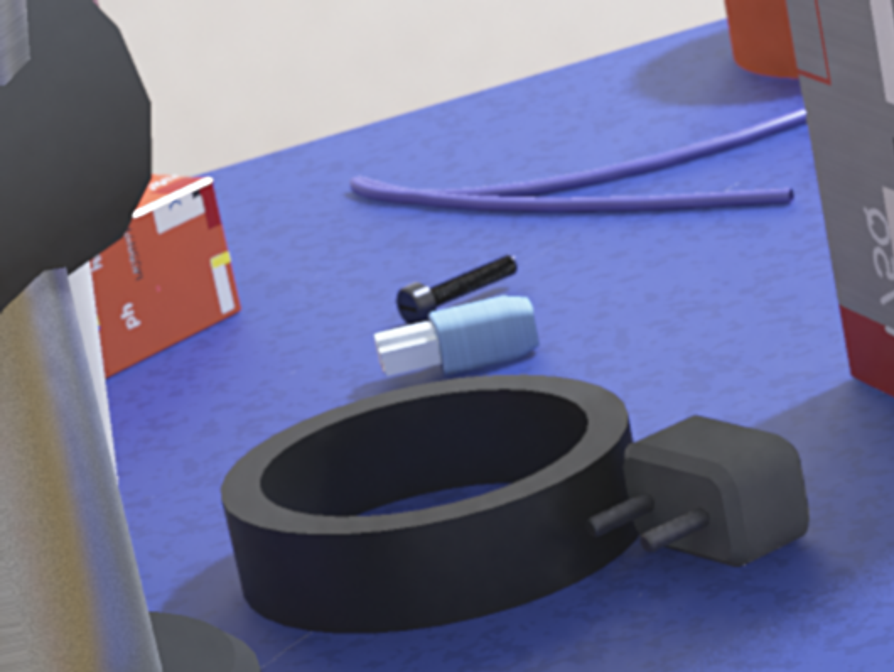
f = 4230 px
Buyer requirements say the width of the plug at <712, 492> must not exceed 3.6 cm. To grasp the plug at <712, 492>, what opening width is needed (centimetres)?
4.3

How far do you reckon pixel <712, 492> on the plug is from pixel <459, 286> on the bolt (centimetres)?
22.8

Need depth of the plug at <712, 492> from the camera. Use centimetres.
91.5

